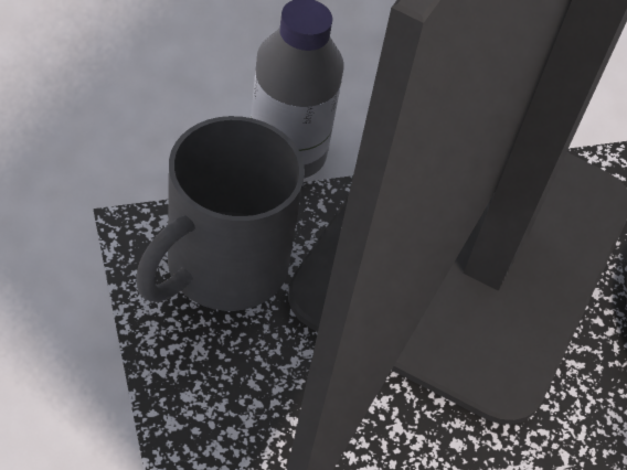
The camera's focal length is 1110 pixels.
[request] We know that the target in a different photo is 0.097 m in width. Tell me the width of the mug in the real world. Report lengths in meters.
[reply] about 0.07 m
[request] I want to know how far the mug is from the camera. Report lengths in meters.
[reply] about 0.613 m
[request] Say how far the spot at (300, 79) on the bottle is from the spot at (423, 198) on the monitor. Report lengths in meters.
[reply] about 0.309 m
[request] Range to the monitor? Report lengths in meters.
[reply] about 0.377 m
